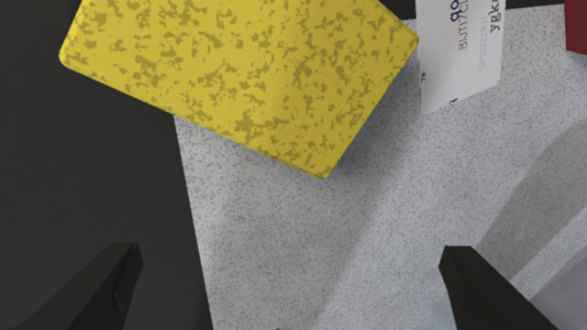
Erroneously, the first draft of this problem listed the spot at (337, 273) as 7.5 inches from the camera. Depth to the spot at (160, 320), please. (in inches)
9 inches.
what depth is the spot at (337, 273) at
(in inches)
10.5 inches.
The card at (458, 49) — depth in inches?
8.4 inches.
